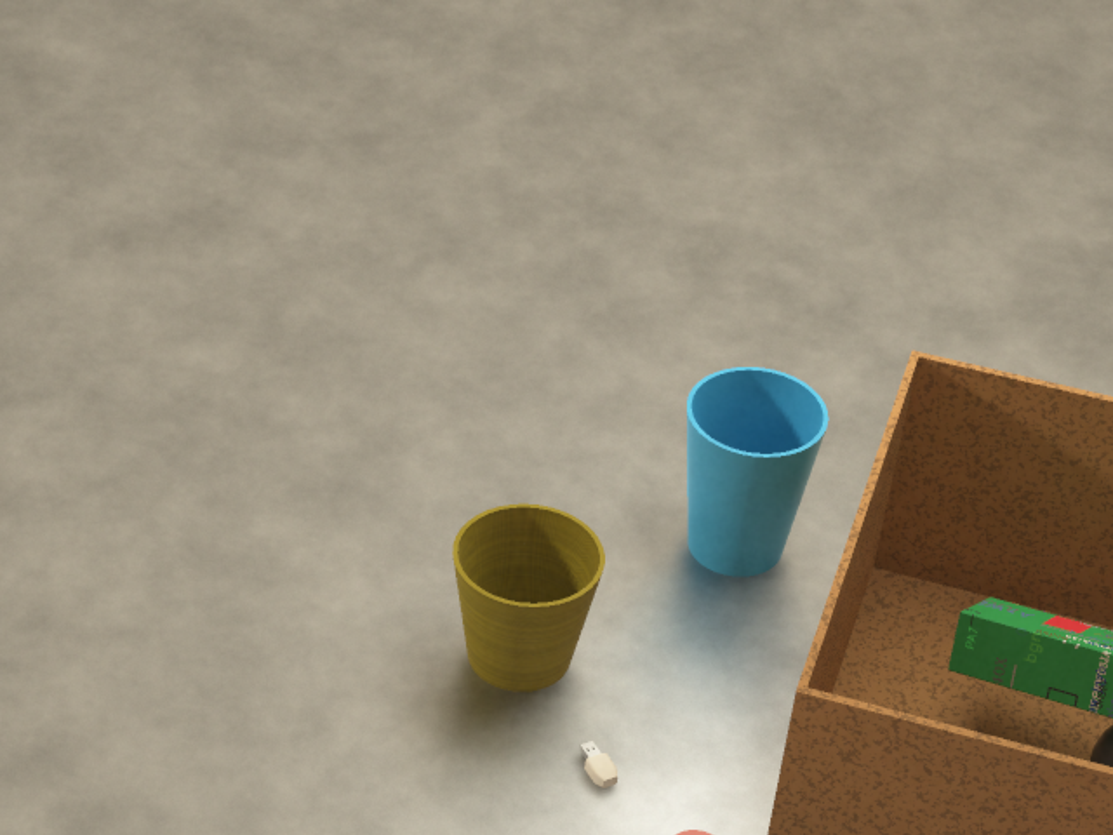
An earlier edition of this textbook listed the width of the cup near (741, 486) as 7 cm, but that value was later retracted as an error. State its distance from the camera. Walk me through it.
Physical span ≈ 7.3 cm
Edges: (687, 472), (809, 472)
Span in the image = 809 − 687 = 122 px
Focal length ≈ 2740 px
Depth = focal length × physical span ÷ span in the image = 2740 × 7.3 ÷ 122 = 164.0 cm
